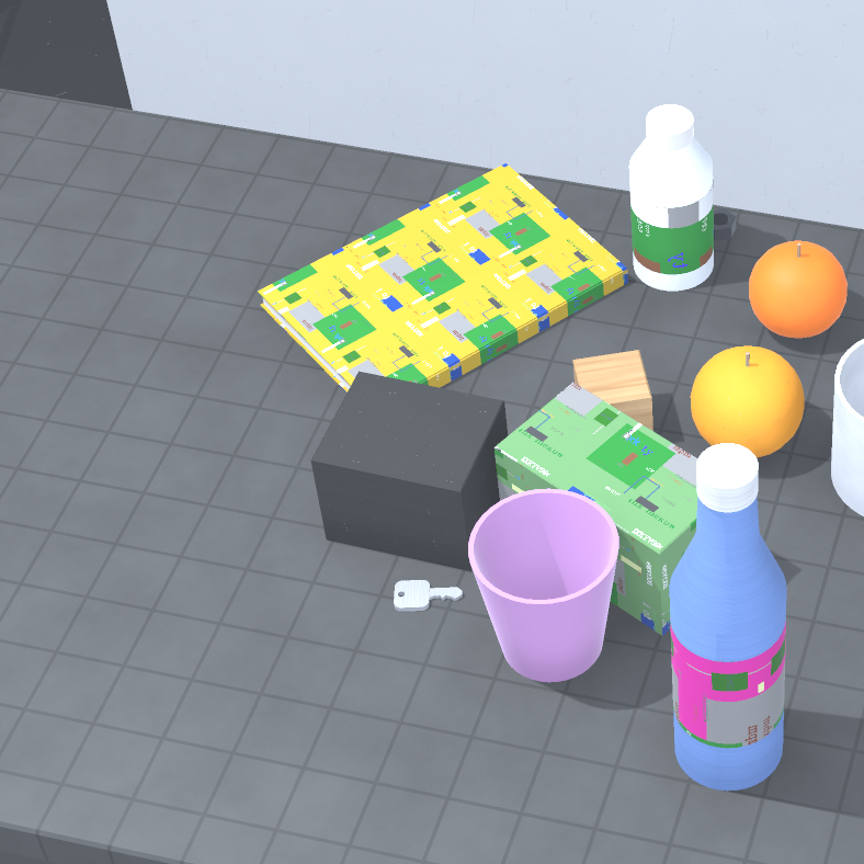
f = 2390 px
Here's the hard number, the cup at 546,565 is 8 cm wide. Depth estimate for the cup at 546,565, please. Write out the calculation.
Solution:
Actual size = 8.0 cm, as given
Endpoints: (473, 572), (610, 595)
Apparent size = sqrt((610 - 473)^2 + (595 - 572)^2) = 139 px
Distance = focal length * actual size / apparent size = 2390 * 8.0 / 139 = 137.6 cm
